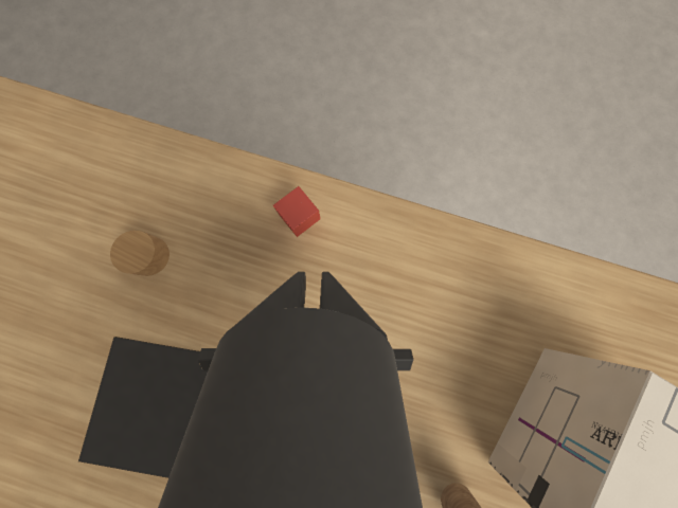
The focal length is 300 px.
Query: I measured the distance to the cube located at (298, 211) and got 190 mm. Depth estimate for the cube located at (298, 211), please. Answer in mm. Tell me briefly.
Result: 190mm.
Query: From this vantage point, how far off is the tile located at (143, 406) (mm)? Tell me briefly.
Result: 187mm.
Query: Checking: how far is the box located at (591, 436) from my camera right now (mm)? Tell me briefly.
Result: Depth: 137mm.
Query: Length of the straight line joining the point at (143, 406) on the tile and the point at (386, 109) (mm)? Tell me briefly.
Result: I get 1145mm.
